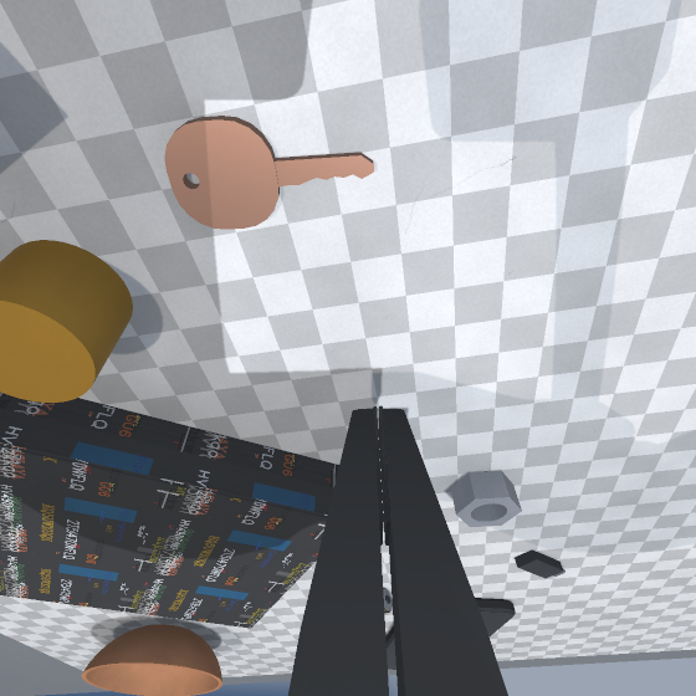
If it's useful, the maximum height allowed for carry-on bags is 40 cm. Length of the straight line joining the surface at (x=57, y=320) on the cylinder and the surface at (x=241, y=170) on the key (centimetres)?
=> around 5.8 cm
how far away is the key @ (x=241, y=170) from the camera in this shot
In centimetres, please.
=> around 10.8 cm
